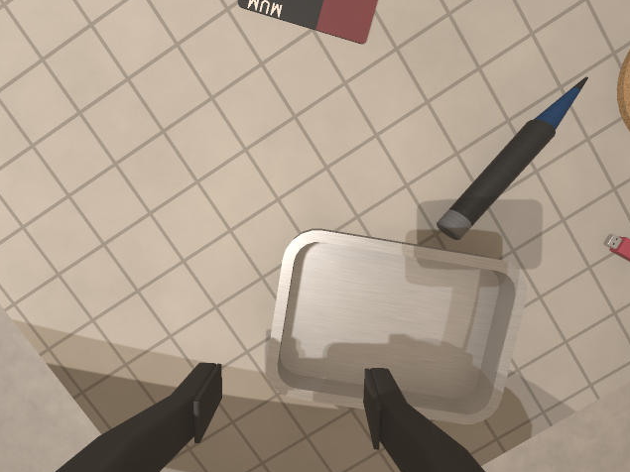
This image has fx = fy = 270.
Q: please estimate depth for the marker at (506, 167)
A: 16.8 cm
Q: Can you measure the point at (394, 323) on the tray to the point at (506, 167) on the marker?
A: 12.4 cm
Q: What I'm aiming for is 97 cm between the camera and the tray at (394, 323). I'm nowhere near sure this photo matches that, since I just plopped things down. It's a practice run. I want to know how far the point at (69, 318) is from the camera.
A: 19.4 cm
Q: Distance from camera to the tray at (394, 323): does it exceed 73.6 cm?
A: nope
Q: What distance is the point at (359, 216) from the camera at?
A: 18.8 cm
